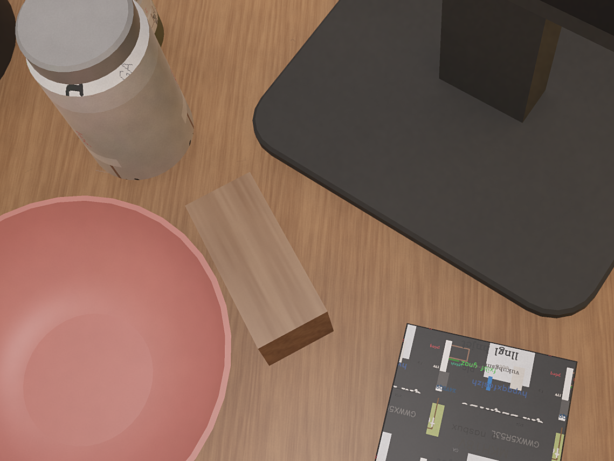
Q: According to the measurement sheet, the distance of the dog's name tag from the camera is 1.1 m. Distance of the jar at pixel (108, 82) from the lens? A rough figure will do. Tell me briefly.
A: Close to 0.43 m.
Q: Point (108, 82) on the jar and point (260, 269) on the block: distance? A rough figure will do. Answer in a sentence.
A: The distance is about 0.12 m.
